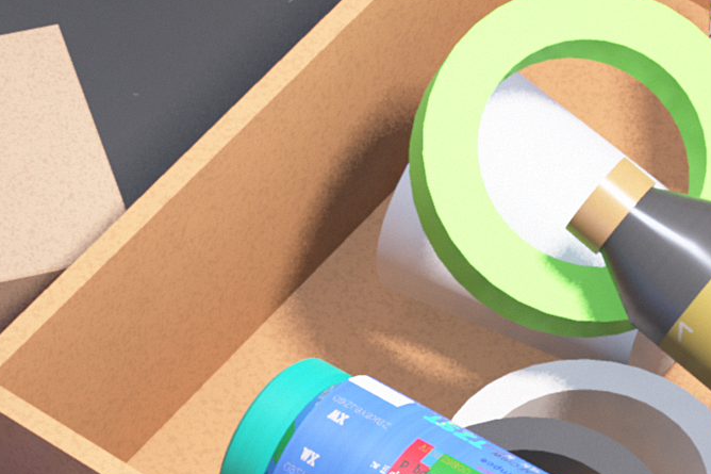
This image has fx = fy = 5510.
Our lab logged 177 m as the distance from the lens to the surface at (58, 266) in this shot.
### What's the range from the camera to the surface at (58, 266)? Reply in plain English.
It looks closer to 177 cm, so I'd double-check that 177 m.

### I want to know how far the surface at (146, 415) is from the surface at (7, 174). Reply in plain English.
roughly 9 cm

